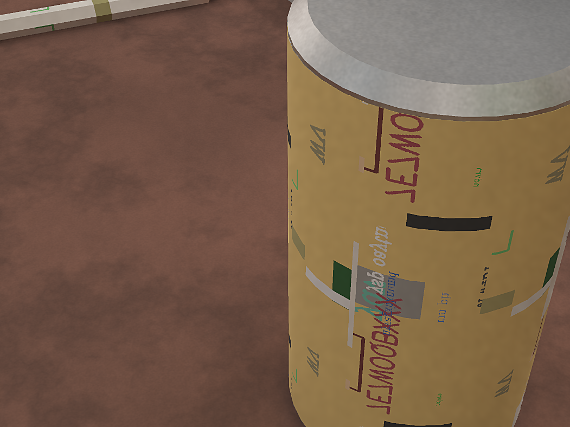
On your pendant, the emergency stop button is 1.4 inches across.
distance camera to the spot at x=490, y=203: 6.6 inches
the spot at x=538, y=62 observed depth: 6.3 inches
